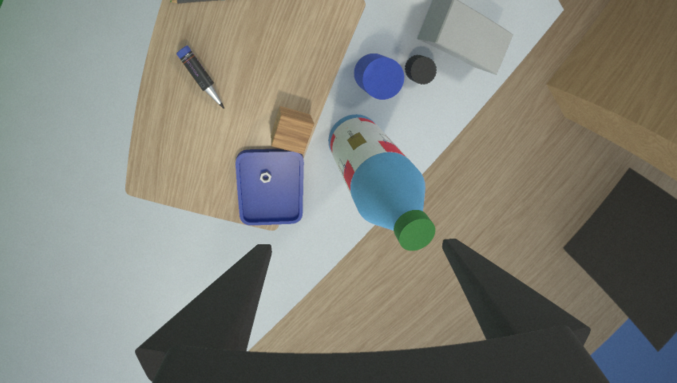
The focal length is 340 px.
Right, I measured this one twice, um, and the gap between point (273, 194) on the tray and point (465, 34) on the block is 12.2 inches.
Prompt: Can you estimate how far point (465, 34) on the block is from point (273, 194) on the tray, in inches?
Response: 12.2 inches.

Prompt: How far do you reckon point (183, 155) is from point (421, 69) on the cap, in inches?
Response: 12.2 inches.

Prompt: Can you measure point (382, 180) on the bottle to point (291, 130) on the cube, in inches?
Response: 5.4 inches.

